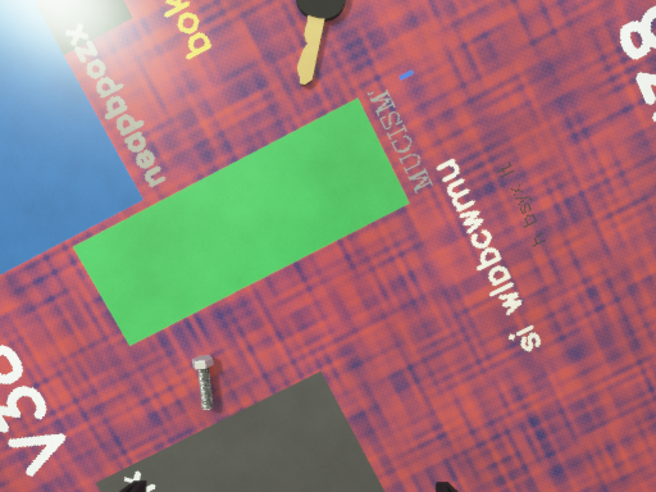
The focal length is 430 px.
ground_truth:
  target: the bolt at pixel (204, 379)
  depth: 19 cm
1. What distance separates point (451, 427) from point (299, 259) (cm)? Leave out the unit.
10.5
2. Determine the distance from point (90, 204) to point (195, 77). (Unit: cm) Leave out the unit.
7.2
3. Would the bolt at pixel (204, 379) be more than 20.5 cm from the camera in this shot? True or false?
False.
